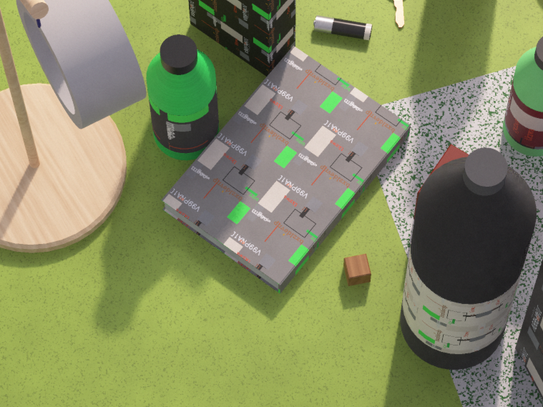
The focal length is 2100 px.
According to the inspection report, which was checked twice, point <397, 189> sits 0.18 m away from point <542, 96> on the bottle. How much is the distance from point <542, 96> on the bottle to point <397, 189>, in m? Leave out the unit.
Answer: 0.18
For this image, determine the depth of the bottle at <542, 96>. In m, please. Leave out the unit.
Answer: 1.92
